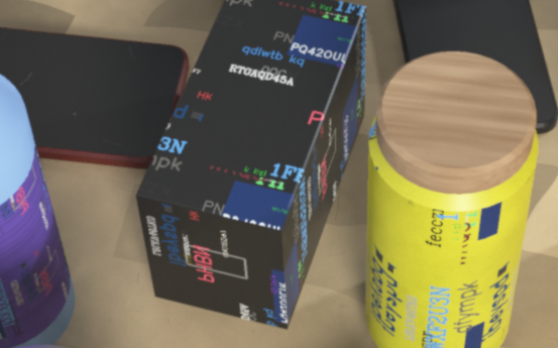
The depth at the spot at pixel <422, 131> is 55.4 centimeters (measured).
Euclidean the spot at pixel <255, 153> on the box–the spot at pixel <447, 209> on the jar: 10.9 centimeters
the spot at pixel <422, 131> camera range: 55.4 centimeters
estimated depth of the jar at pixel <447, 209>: 55.7 centimeters
